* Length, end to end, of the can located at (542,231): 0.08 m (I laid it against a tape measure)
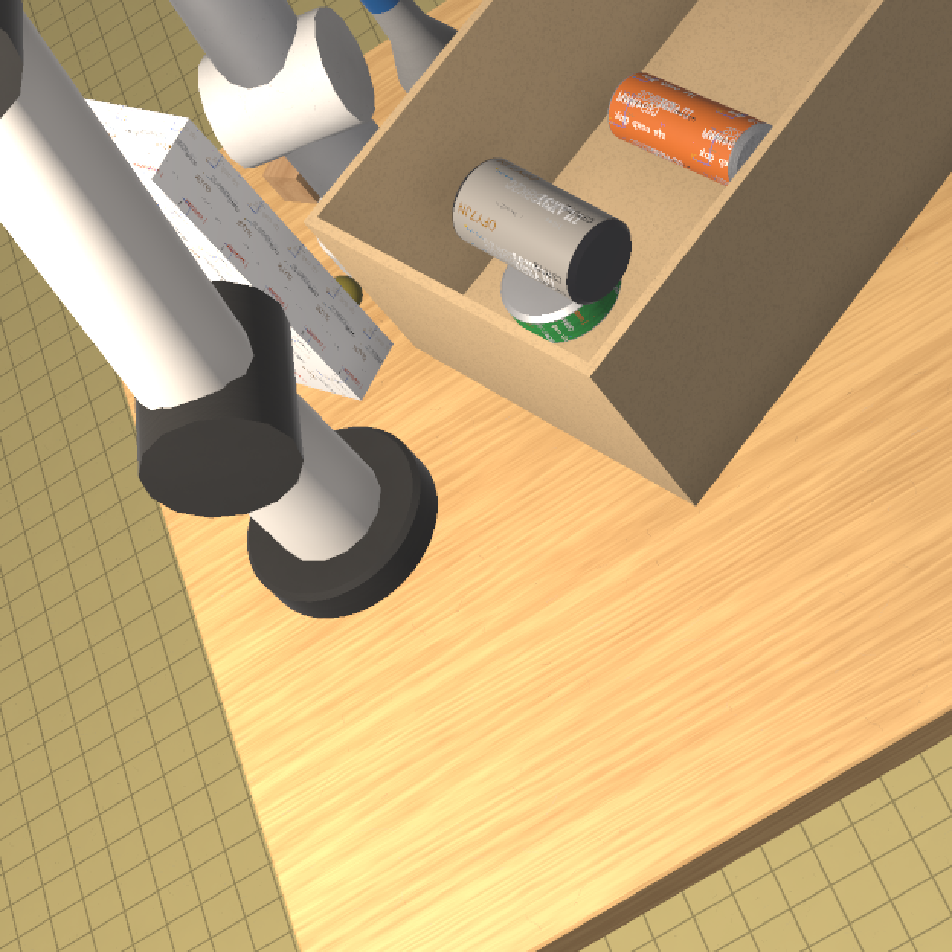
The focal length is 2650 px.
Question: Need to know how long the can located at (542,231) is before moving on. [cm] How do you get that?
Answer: Actual size ≈ 8.0 cm (your figure)
No estimate is needed, so the answer is 8.0 cm.
